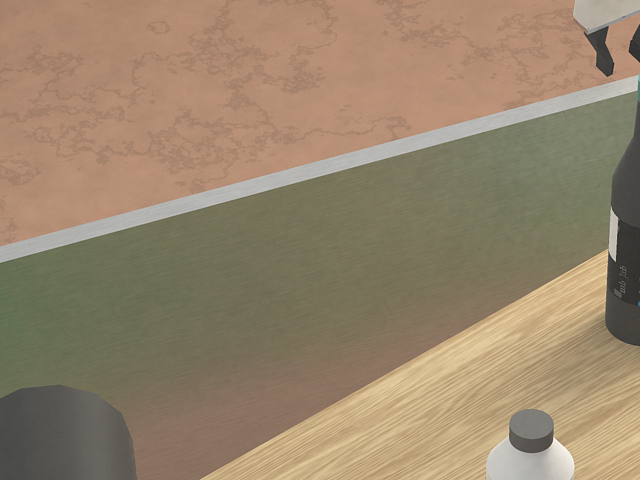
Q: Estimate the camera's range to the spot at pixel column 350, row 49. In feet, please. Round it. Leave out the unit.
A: 14
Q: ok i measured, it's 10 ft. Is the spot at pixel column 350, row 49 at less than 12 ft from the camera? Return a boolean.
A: true
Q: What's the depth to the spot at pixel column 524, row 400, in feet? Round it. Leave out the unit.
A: 5
